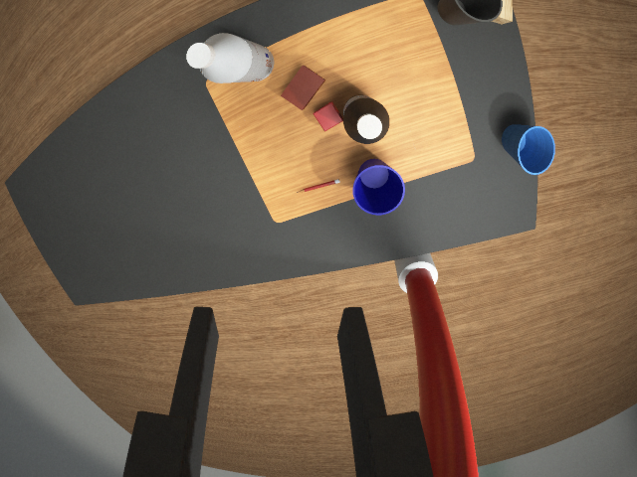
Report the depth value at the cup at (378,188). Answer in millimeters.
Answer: 550
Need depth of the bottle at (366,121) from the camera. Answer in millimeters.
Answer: 338
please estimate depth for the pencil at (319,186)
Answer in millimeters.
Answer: 560
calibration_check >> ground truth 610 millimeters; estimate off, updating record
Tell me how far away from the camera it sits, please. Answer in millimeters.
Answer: 610
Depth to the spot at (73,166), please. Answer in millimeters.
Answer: 633
